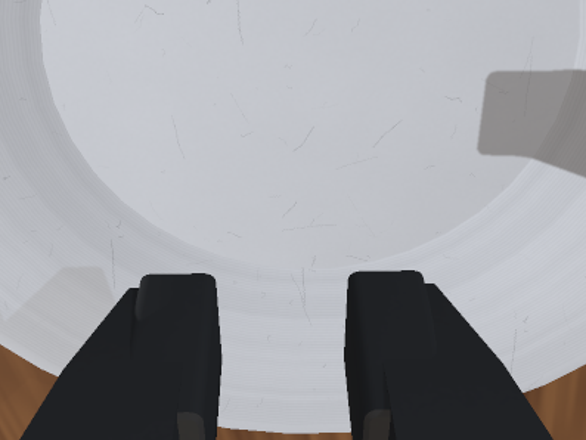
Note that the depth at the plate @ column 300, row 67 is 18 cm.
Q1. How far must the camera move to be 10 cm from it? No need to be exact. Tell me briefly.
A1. That would be 8 cm.

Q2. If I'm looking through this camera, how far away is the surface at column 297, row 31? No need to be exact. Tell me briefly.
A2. That's 17 cm.

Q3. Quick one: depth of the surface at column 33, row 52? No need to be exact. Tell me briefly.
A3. Depth: 18 cm.

